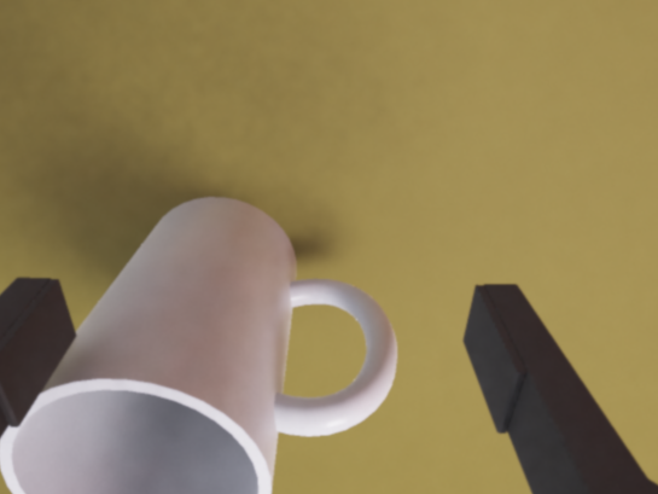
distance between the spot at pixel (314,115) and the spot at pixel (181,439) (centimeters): 13
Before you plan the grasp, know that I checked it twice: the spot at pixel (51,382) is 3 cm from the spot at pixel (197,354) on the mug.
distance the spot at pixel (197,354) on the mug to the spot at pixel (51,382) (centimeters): 3
